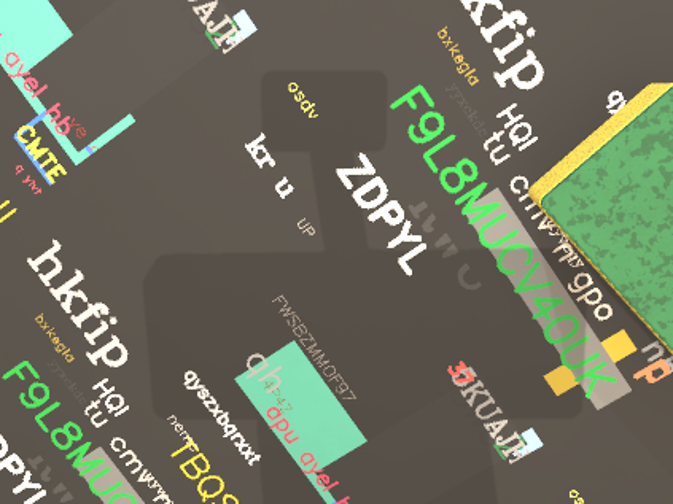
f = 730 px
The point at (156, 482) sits 39.6 cm from the camera.
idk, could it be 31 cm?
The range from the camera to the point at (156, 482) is 39.6 cm.
